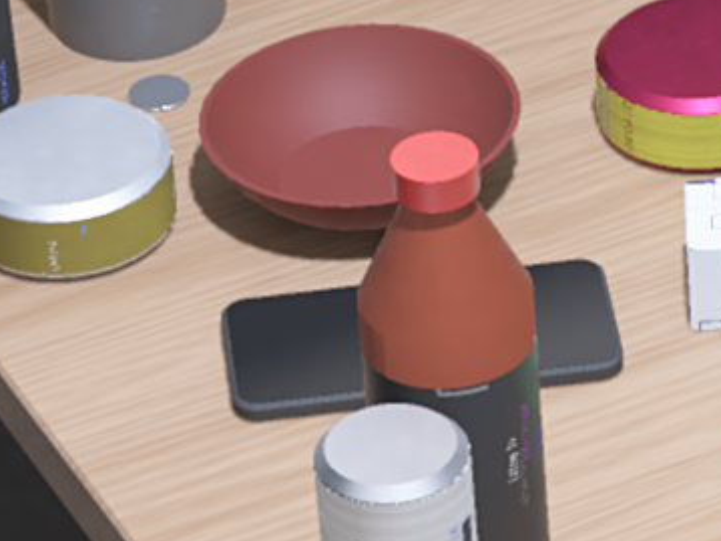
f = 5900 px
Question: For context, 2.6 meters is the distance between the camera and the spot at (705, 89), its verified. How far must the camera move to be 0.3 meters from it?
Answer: 2.3 meters.

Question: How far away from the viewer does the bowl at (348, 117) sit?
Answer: Approximately 2.66 meters.

